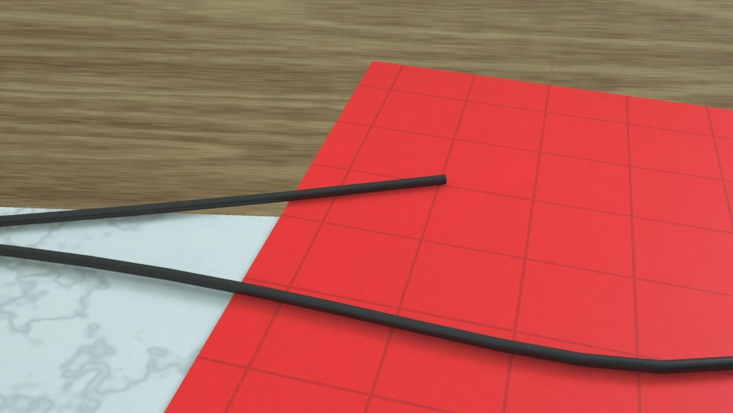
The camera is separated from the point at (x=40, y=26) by 0.586 m.
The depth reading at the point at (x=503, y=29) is 0.58 m.
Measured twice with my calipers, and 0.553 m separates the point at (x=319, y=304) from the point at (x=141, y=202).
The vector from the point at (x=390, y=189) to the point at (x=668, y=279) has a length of 0.093 m.
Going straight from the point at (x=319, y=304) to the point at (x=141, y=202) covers 0.553 m.
